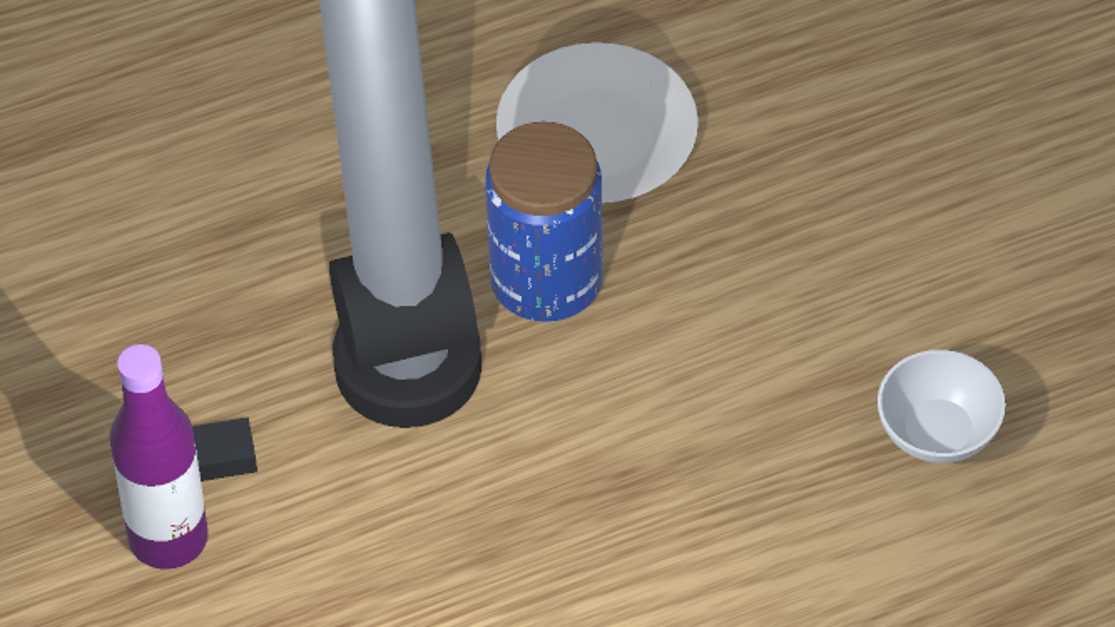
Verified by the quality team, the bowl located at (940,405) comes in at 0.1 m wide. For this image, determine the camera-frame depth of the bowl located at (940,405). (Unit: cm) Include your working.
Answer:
Physical size ≈ 10.0 cm (from the question)
Edge pixels: (878, 406), (1003, 406)
Apparent size = 1003 - 878 = 125 px
Focal length ≈ 4370 px
Depth = focal length × physical size / apparent size = 4370 × 10.0 / 125 = 349.6 cm
